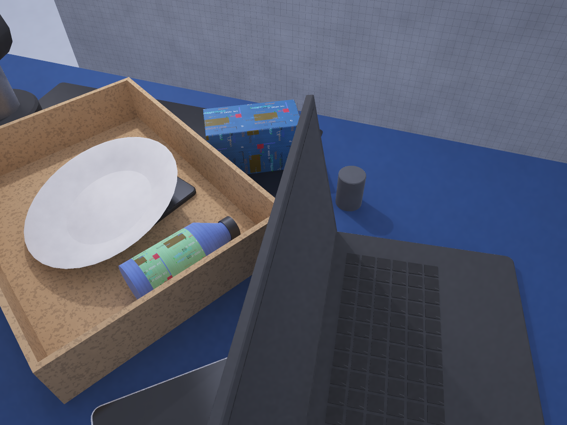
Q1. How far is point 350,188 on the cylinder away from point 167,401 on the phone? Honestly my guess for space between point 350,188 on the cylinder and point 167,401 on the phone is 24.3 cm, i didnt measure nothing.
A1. around 33.5 cm

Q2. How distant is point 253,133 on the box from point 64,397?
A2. around 38.8 cm

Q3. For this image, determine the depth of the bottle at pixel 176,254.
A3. around 49.6 cm

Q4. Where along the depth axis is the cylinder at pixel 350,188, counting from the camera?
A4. around 58.8 cm

